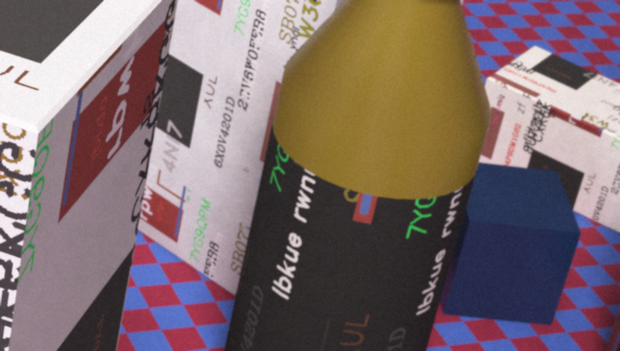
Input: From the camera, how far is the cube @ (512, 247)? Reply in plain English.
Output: The depth of the cube @ (512, 247) is 648mm.
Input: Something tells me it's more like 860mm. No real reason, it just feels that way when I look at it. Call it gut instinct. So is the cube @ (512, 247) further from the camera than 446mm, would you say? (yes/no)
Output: yes
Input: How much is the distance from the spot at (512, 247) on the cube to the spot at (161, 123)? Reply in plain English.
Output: As the crow flies, the spot at (512, 247) on the cube to the spot at (161, 123) is 128mm.
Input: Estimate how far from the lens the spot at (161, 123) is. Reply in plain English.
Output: The scene depth at the spot at (161, 123) is 644mm.
